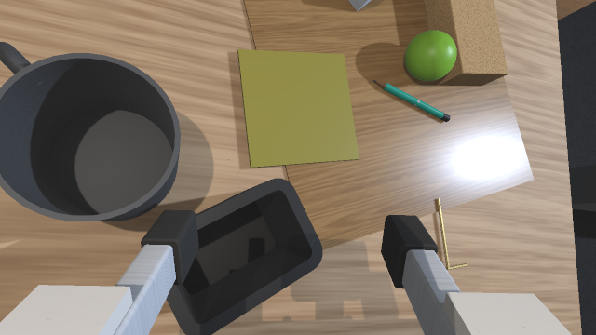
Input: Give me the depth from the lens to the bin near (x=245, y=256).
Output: 292 millimeters
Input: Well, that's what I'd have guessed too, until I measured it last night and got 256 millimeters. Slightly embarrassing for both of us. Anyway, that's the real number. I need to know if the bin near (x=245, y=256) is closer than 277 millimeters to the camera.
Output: yes
